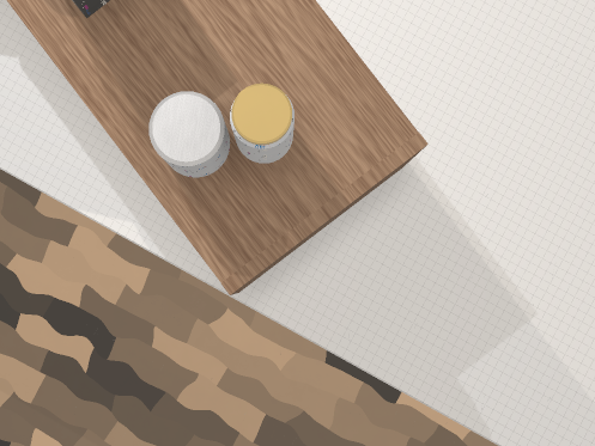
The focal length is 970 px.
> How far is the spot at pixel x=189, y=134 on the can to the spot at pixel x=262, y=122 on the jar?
3.1 inches.
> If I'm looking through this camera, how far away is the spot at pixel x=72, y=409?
83.7 inches.
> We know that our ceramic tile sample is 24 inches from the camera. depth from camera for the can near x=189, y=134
37 inches.
